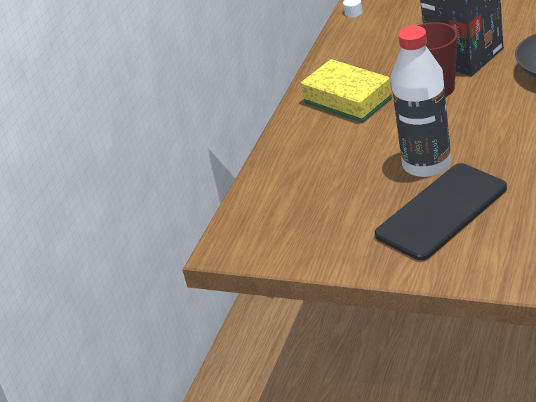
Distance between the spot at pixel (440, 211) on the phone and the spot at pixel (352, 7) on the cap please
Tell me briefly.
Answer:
Just about 0.5 meters.
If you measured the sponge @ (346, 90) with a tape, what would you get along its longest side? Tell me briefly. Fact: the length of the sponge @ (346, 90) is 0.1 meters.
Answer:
From what you told me, 0.1 meters.
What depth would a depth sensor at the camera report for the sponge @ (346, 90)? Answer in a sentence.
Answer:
That's 1.3 meters.
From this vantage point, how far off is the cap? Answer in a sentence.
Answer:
It's 1.5 meters away.
